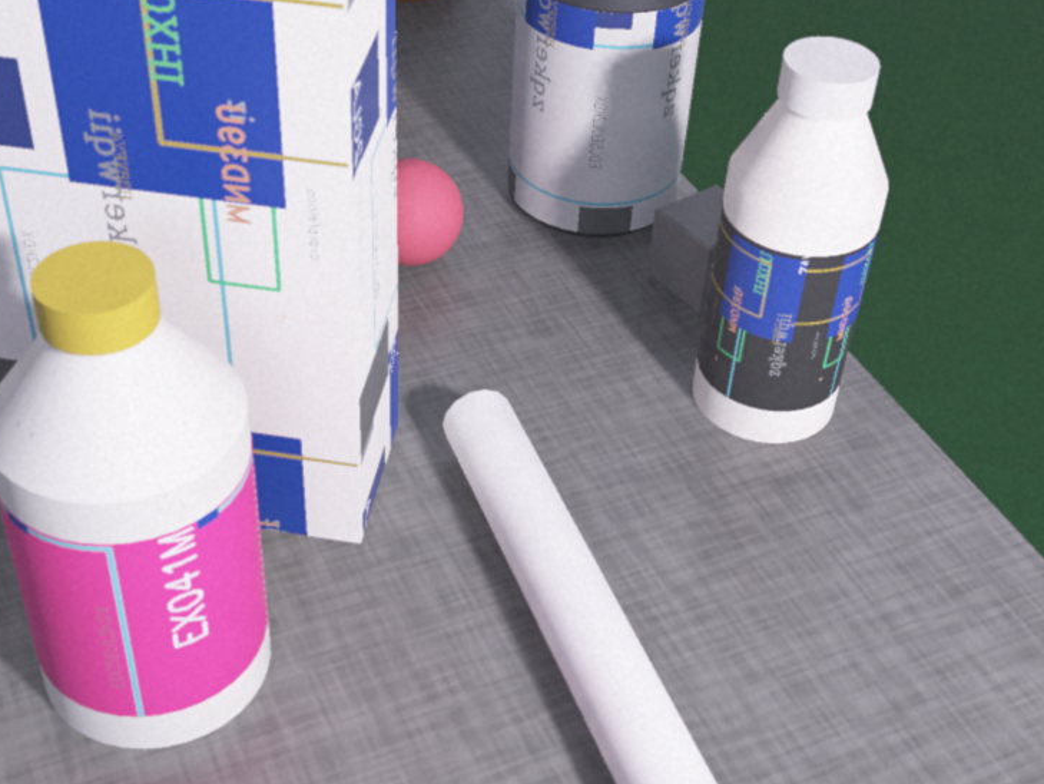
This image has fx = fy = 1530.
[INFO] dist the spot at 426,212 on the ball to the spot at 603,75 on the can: 87 mm
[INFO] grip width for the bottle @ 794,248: 51 mm
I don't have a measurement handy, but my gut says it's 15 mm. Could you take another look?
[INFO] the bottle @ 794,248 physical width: 51 mm
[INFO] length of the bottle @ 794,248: 145 mm
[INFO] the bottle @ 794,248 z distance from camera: 500 mm
